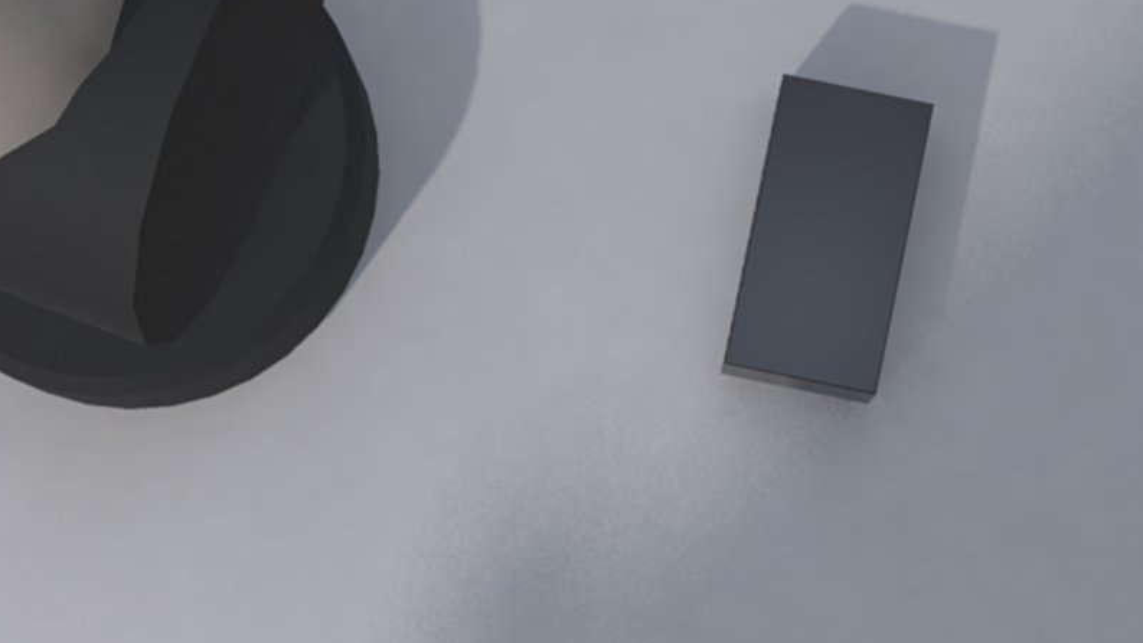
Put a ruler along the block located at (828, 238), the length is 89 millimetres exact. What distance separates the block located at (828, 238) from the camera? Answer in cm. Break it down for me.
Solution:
True span = 8.9 cm, as given
Edge pixels: (797, 388), (858, 88)
Apparent span = sqrt((858 - 797)^2 + (388 - 88)^2) = 306 px
Focal length: about 2210 px
Depth = focal length * true span / apparent span = 2210 * 8.9 / 306 = 64.3 cm
